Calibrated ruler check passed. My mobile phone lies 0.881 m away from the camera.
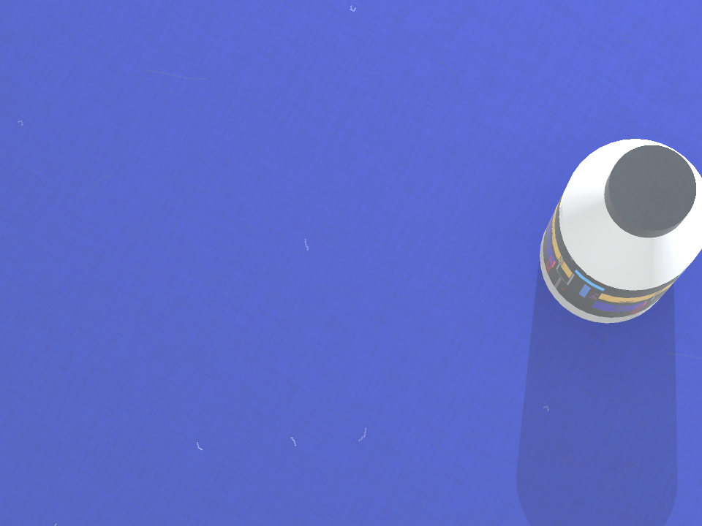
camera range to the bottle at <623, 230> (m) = 0.793
